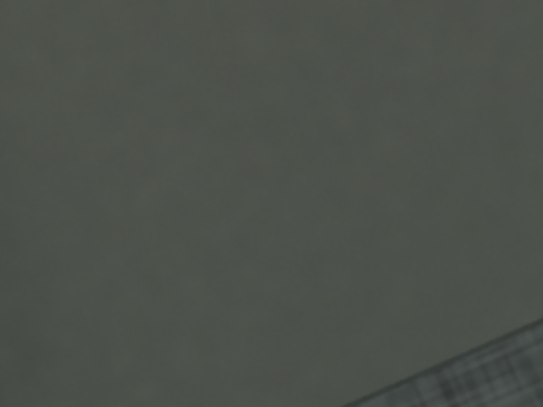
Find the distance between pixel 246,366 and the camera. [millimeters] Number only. 1182
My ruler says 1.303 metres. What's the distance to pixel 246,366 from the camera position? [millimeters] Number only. 1303
